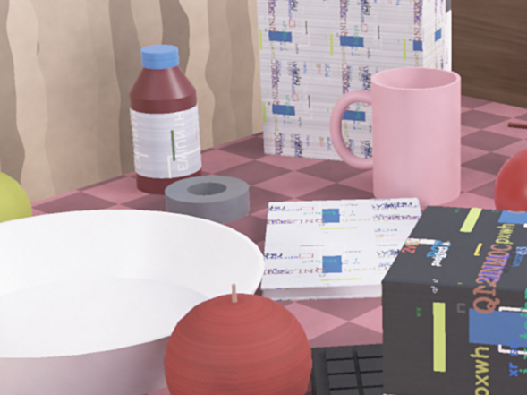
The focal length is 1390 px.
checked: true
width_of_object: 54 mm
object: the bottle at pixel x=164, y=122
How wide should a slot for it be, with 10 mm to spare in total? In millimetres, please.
Going by the figure you gave, it's 64 mm.

